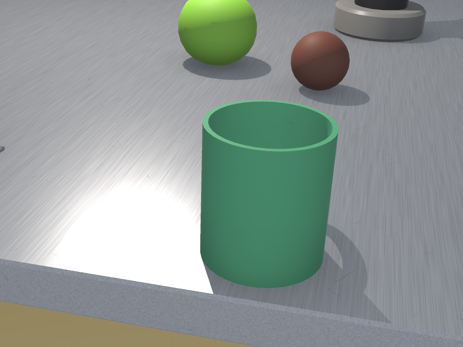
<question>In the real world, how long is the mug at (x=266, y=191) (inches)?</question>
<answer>4.2</answer>
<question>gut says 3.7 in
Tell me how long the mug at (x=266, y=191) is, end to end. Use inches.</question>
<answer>4.2</answer>
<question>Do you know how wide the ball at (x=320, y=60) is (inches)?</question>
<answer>2.2</answer>
